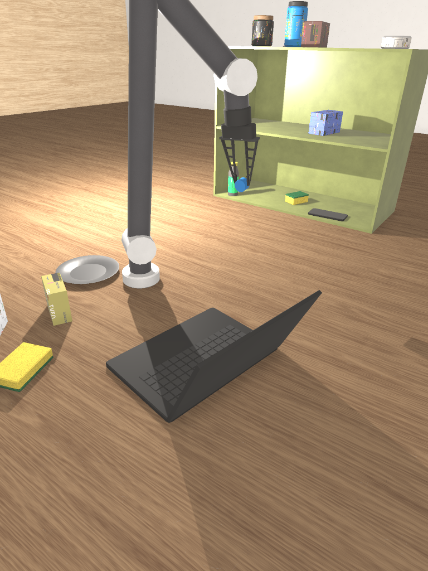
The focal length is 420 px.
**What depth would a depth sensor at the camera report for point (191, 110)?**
About 436.3 centimeters

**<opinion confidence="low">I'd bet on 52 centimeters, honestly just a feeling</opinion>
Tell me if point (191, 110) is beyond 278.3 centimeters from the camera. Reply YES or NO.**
YES

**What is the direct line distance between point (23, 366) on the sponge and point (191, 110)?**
About 405.8 centimeters

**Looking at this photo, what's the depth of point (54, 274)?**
About 104 centimeters

